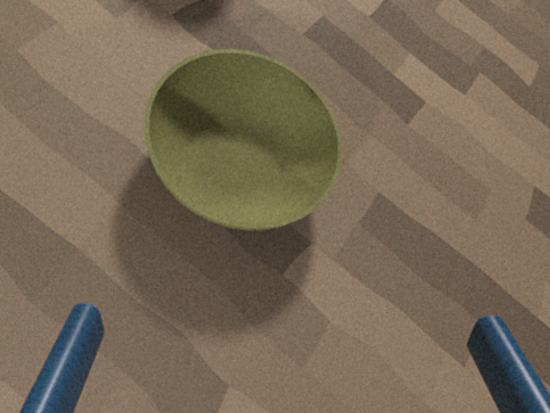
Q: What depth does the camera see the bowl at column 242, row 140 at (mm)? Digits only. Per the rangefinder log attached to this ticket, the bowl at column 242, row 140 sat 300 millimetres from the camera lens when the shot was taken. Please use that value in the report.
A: 300
